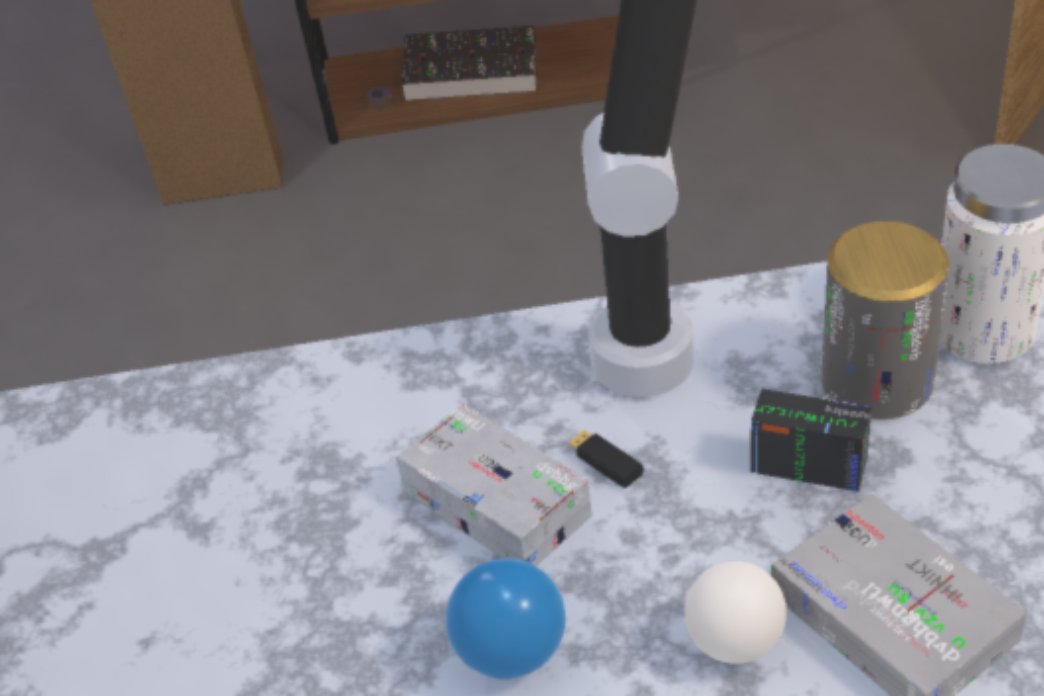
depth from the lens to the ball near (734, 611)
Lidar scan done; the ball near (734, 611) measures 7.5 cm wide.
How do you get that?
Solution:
Actual size ≈ 7.5 cm, as given
Edges: (699, 577), (769, 647)
Size in the image = √((769 − 699)² + (647 − 577)²) = 99 px
Focal length ≈ 1530 px
Distance = focal length × actual size / size in the image = 1530 × 7.5 / 99 = 115.9 cm
